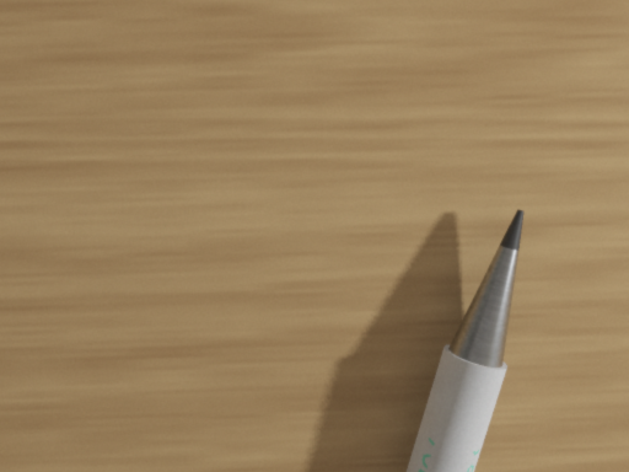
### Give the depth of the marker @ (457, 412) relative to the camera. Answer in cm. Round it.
17 centimeters

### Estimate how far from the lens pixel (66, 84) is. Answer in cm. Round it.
17 centimeters

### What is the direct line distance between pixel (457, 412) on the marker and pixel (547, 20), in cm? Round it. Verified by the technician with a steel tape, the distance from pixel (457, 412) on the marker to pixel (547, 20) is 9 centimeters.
9 centimeters

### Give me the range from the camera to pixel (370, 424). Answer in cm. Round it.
19 centimeters

